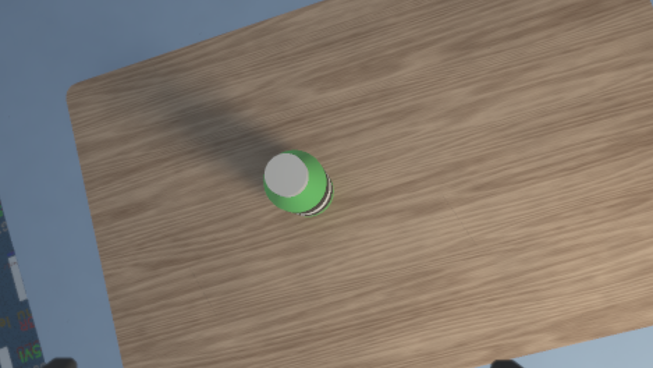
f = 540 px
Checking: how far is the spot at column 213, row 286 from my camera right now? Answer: Roughly 51.1 cm.
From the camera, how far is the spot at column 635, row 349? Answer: Roughly 47.6 cm.
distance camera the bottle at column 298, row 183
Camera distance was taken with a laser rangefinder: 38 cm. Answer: 38 cm.
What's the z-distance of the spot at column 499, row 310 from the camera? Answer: Roughly 49.3 cm.
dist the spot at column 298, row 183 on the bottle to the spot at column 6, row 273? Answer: Roughly 119.3 cm.
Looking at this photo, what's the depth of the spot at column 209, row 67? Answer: Roughly 53.9 cm.
